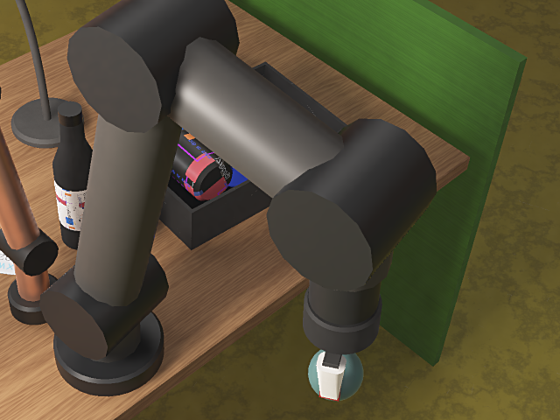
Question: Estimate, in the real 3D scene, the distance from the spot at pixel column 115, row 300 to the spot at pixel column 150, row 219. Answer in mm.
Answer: about 150 millimetres

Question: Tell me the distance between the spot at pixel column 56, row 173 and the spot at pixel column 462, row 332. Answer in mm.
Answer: about 1102 millimetres

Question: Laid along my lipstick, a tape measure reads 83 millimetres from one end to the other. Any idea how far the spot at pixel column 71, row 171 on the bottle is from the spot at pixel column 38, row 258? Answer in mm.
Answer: about 133 millimetres

